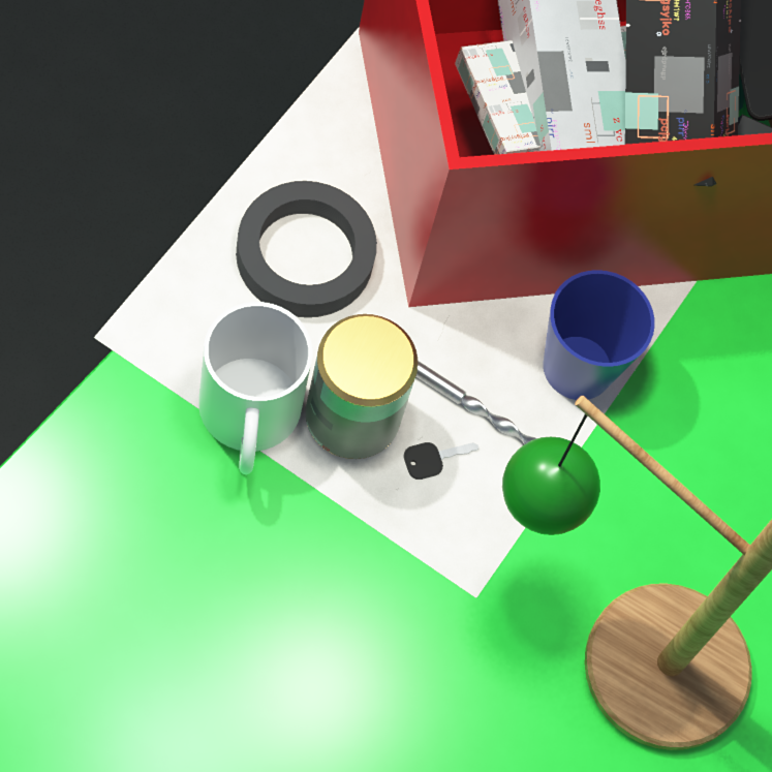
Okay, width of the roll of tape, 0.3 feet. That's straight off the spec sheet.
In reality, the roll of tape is 0.3 feet wide.
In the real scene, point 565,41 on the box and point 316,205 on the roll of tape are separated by 0.7 feet, point to point.
